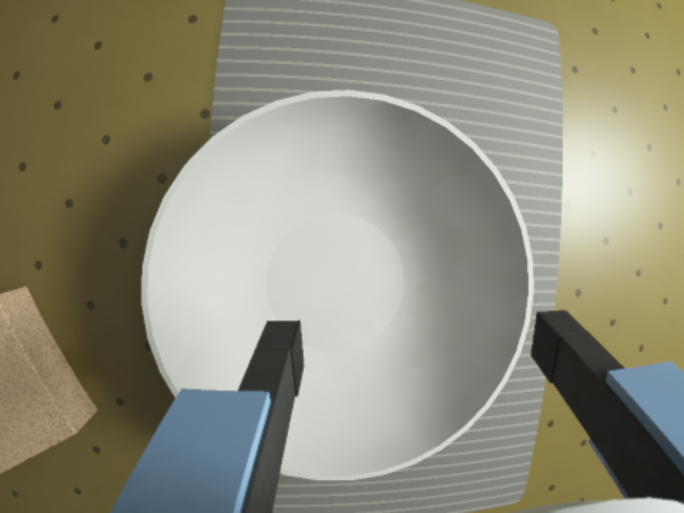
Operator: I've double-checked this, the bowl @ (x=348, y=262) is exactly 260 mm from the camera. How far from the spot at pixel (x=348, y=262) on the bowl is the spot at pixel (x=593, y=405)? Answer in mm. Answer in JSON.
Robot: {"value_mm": 184}
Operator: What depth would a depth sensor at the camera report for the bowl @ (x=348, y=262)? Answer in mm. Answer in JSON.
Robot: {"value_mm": 260}
